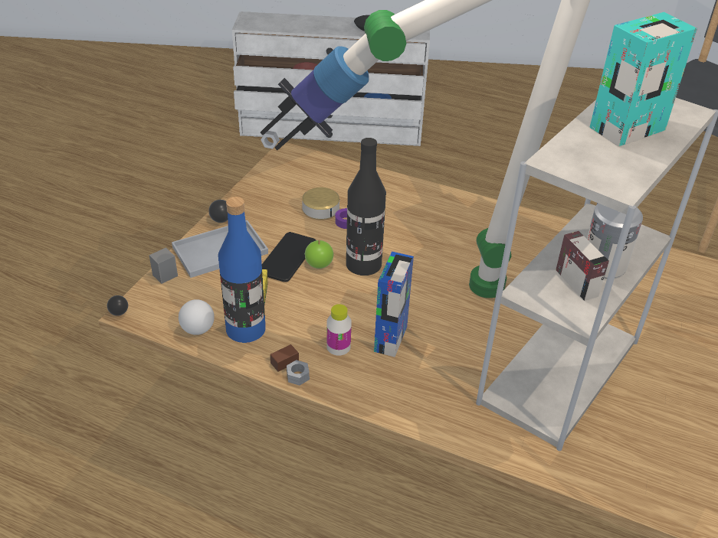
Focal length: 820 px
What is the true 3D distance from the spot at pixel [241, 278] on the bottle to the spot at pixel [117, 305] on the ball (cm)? 29
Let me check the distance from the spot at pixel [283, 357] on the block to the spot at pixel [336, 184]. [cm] 60
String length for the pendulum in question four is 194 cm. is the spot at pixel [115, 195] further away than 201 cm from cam Yes.
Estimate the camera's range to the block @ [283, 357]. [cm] 150
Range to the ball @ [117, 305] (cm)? 158
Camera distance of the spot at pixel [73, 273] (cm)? 271
